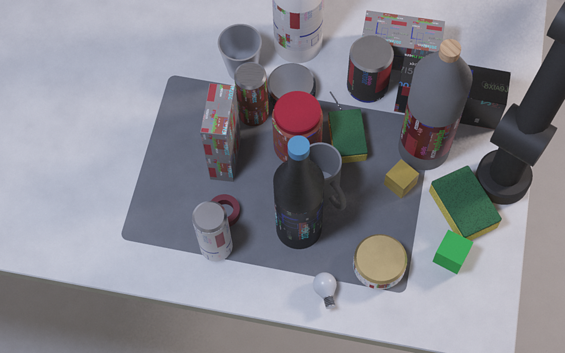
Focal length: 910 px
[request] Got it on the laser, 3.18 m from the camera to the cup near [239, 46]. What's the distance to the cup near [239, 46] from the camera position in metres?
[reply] It's 3.18 m away.
